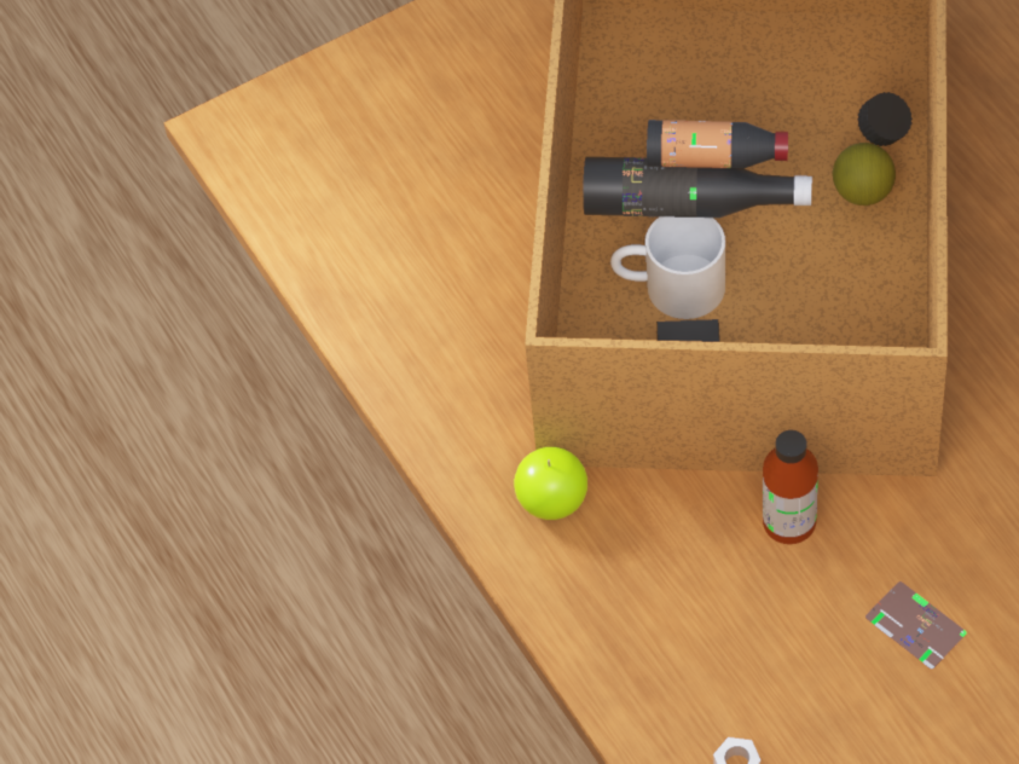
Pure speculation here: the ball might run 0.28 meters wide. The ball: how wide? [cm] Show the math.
Distance from the camera ≈ 337.6 cm
Edge pixels: (833, 174), (895, 174)
Size in the image = 895 - 833 = 62 px
Focal length ≈ 3230 px
Physical size = distance from the camera * size in the image / focal length = 337.6 * 62 / 3230 = 6.5 cm
